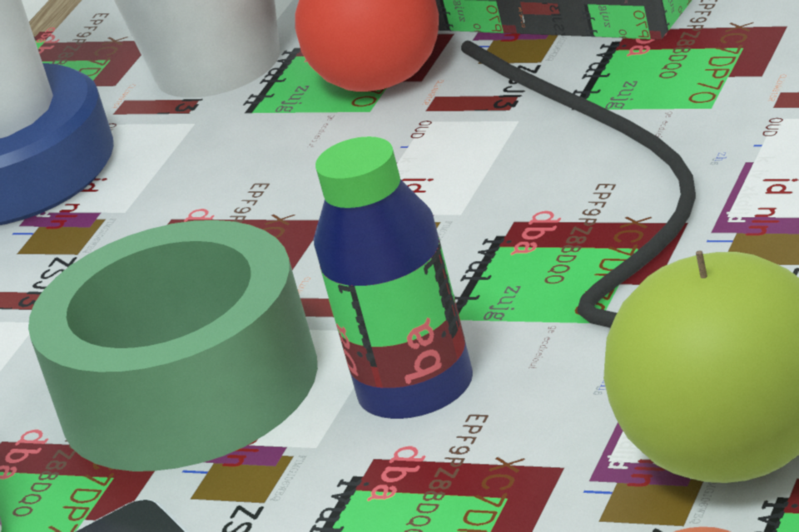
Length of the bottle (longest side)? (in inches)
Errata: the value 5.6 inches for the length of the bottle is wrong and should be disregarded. 4.4
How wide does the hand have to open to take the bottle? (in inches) 1.8
